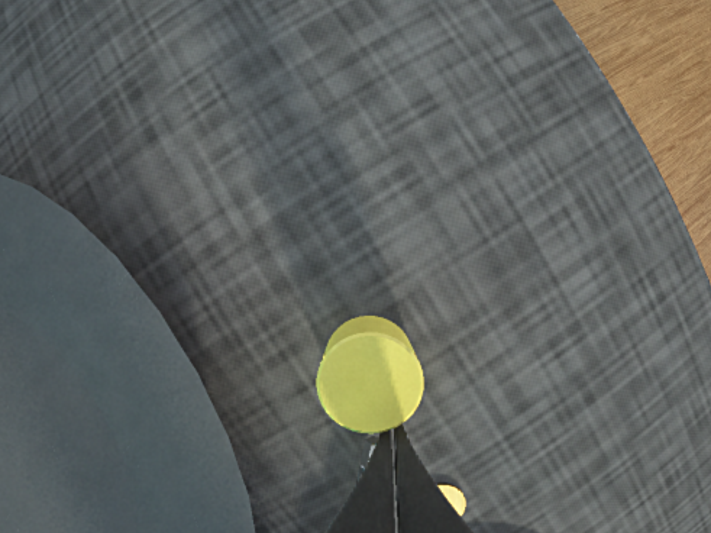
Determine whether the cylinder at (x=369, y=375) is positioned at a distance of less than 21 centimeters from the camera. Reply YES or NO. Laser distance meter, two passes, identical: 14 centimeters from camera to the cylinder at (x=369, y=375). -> YES
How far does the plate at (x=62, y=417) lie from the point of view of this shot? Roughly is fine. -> 17 centimeters
